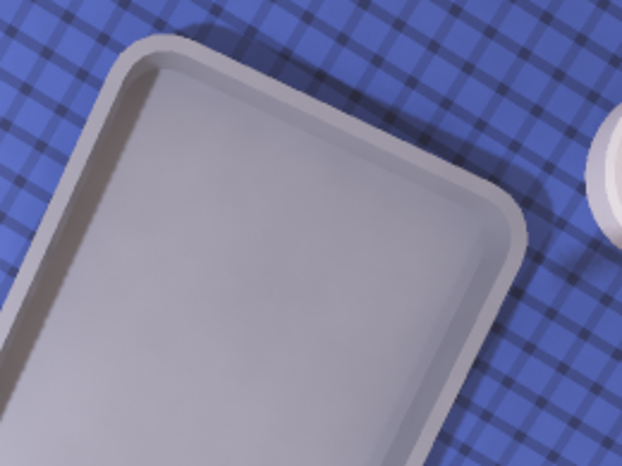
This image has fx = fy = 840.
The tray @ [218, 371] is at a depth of 16.1 inches.
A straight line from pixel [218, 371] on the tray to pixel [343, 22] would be 7 inches long.
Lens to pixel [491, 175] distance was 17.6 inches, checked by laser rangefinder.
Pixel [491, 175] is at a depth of 17.6 inches.
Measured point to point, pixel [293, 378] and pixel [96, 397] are 3.8 inches apart.
